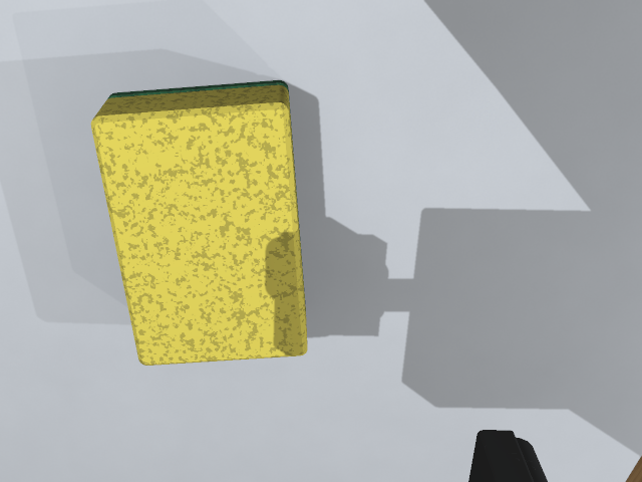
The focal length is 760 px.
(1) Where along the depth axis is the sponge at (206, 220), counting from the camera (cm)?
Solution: 29 centimetres.
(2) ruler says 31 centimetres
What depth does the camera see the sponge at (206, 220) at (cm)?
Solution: 31 centimetres.
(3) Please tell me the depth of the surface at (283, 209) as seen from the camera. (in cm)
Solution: 30.9 centimetres.
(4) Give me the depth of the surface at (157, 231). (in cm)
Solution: 31.1 centimetres.
